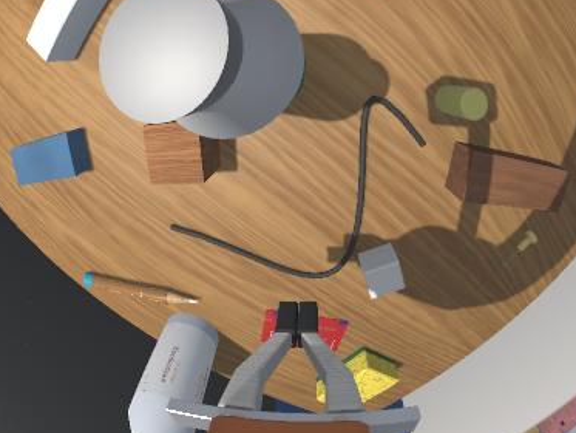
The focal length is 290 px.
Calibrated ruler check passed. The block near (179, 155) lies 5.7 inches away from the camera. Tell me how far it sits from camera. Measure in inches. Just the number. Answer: 5.7
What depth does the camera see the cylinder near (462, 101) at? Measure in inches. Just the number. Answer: 4.7
